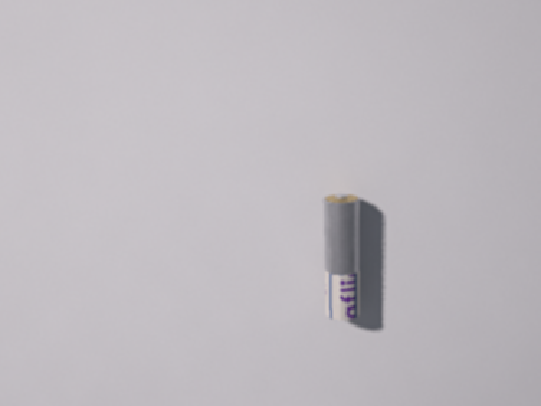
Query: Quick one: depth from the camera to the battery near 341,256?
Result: 24.6 cm
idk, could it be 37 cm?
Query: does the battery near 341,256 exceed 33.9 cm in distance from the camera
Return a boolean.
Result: False
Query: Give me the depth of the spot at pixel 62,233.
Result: 26.7 cm
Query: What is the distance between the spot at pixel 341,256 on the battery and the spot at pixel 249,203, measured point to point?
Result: 4.4 cm
